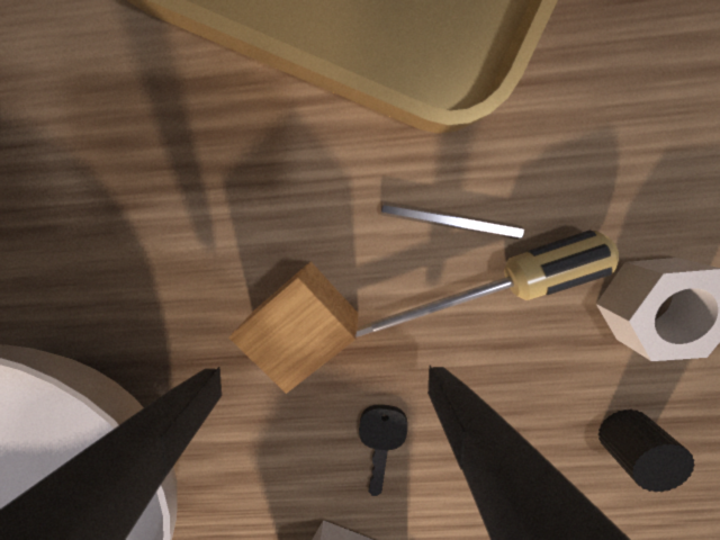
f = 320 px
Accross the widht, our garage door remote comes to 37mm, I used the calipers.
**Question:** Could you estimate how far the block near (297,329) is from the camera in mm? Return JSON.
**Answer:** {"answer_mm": 131}

